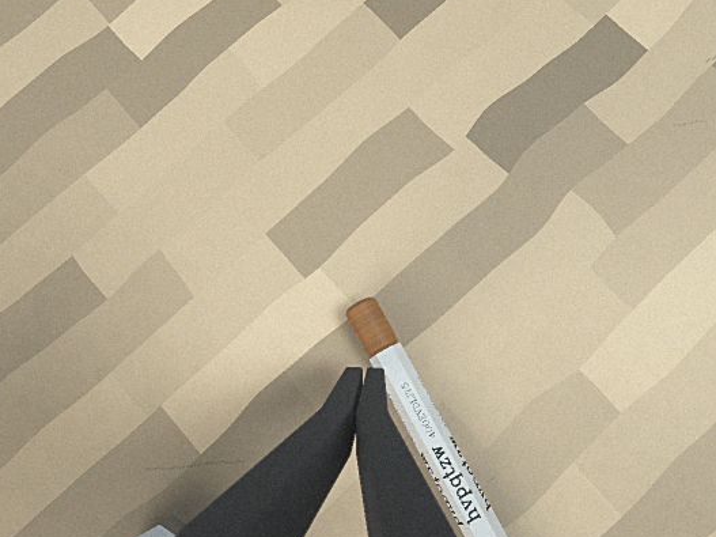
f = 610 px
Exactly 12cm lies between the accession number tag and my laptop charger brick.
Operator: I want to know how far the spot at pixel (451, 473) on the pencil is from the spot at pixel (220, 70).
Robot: 13.9cm
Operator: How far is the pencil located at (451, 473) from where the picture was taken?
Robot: 15.7cm
